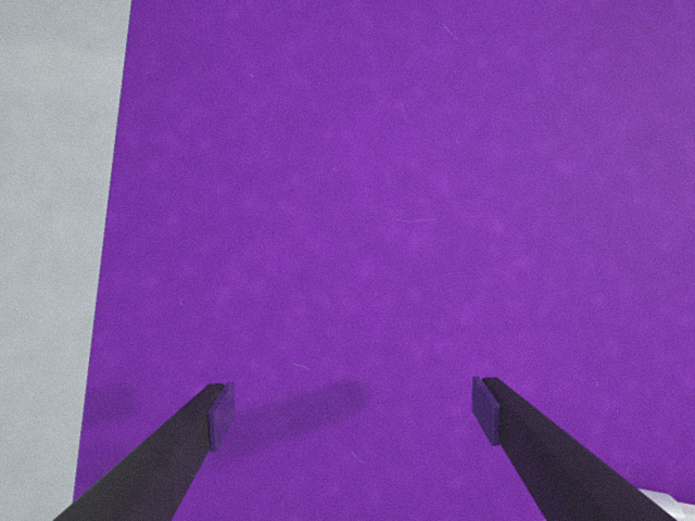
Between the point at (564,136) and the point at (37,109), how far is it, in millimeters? Around 1219 mm, point to point.
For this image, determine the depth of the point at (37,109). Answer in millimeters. 1027 mm.
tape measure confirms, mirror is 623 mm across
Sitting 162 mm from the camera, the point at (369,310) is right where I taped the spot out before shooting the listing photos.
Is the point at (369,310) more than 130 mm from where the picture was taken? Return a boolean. true
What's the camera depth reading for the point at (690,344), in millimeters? 162 mm.
